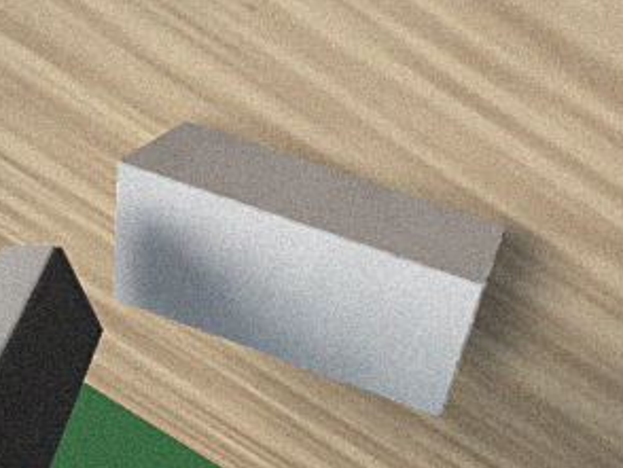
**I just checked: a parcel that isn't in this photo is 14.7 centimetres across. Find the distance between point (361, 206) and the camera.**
11.4 centimetres

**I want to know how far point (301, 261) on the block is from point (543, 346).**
4.5 centimetres

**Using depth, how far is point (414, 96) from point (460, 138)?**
1 centimetre

